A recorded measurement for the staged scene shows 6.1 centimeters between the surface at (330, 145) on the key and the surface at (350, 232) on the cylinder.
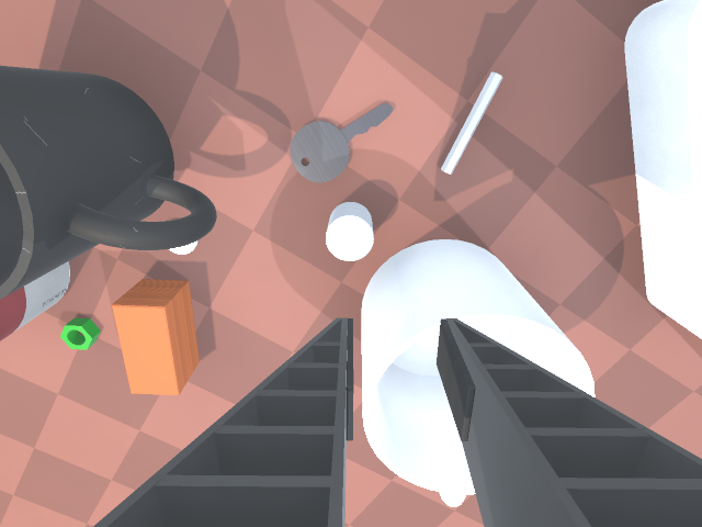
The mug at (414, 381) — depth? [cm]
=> 32.1 centimeters
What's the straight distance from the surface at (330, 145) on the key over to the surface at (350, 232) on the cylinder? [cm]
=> 6.1 centimeters
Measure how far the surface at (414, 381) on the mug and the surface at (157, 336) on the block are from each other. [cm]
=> 19.5 centimeters
